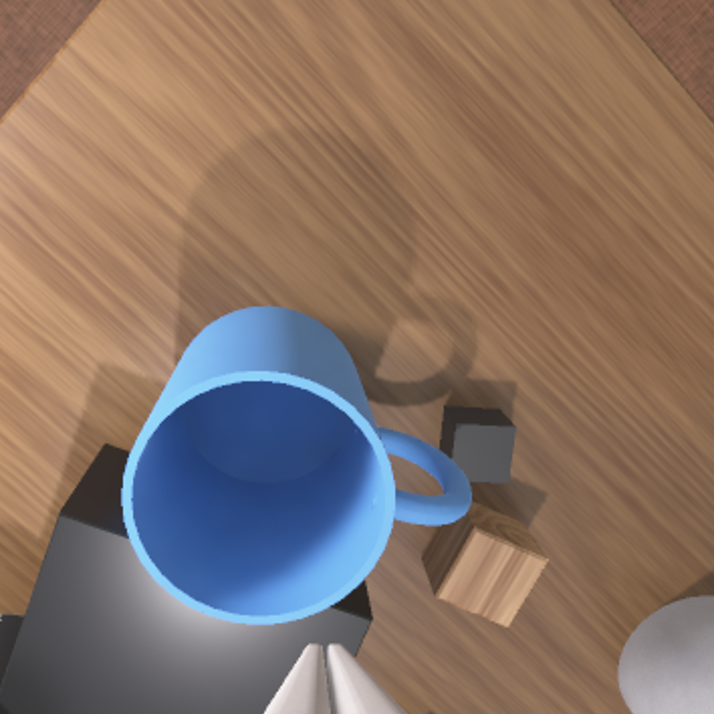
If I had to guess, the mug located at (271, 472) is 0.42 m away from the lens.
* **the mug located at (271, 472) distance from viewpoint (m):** 0.35
